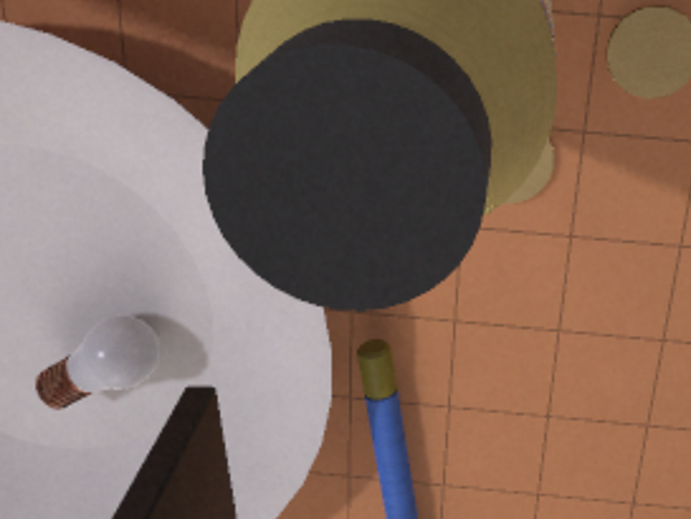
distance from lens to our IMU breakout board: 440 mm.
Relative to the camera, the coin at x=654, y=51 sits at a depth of 194 mm.
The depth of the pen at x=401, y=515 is 260 mm.
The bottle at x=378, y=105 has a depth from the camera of 89 mm.
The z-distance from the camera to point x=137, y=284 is 247 mm.
